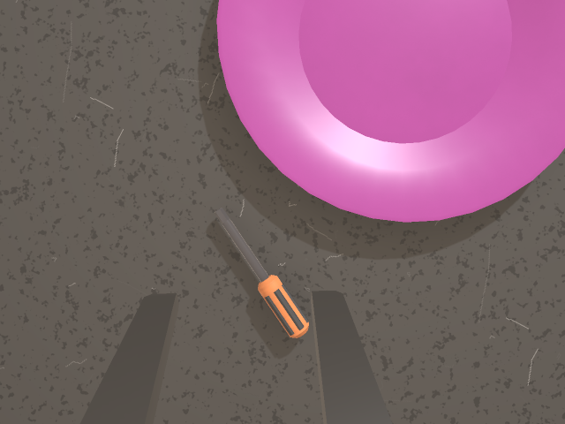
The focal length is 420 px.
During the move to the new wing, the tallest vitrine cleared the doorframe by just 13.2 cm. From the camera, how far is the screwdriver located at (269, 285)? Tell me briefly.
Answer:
29.6 cm from the camera.
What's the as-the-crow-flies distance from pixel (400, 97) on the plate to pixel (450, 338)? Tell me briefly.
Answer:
Close to 18.4 cm.
